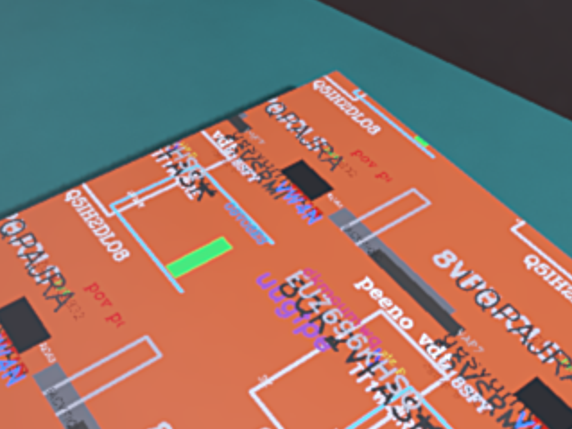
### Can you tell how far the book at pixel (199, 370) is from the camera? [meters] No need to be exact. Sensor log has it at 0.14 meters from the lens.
0.14 meters.

